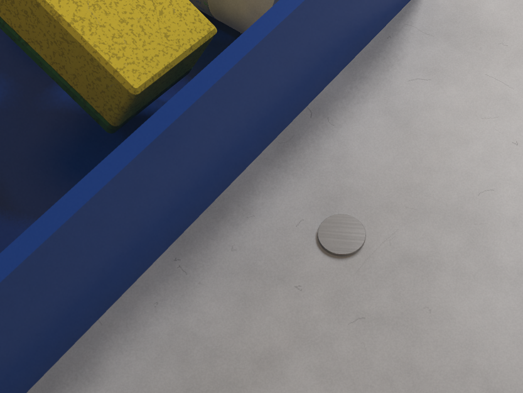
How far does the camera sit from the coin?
approx. 0.41 meters
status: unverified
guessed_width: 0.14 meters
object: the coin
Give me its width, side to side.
approx. 0.023 meters
